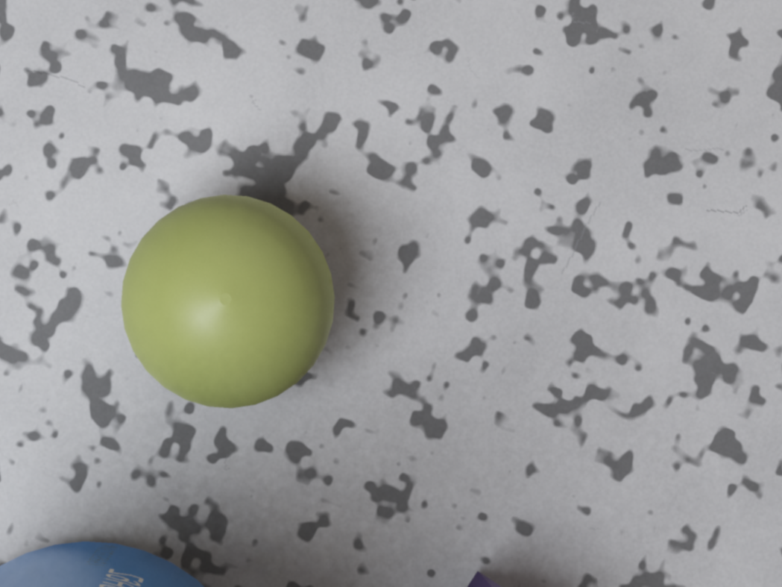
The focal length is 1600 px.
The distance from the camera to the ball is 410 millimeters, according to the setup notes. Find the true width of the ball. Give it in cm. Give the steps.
Depth: about 41.0 cm (your figure)
Edges: (129, 341), (326, 262)
Size in the image = sqrt((326 - 129)^2 + (341 - 262)^2) = 212 px
True size = depth * size in the image / focal length = 41.0 * 212 / 1600 = 5.4 cm
